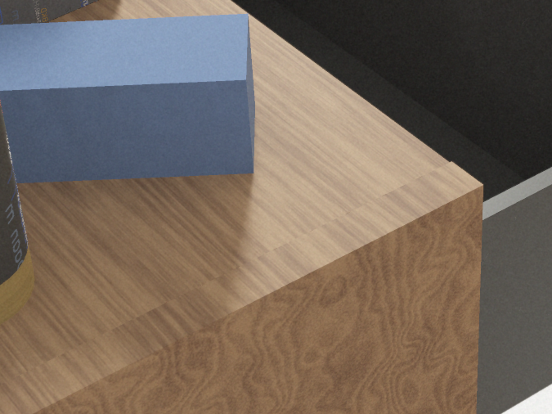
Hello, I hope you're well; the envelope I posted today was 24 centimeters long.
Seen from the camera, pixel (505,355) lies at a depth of 66 centimeters.
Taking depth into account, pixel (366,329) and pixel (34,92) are 14 centimeters apart.
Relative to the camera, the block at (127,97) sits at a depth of 54 centimeters.
